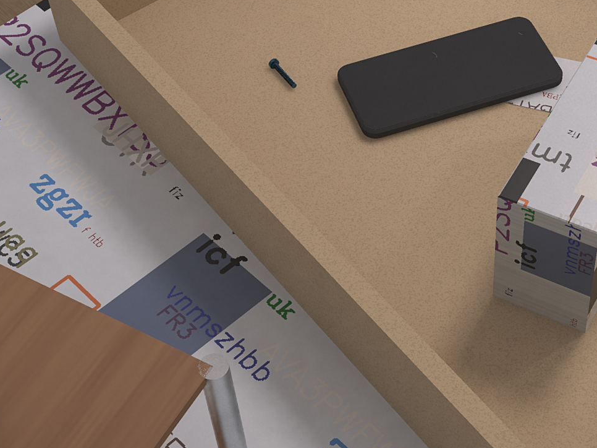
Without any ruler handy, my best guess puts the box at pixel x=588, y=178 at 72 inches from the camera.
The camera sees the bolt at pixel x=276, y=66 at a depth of 39 inches.
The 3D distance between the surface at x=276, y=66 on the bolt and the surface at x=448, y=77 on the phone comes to 5 inches.
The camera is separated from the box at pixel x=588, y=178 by 31 inches.
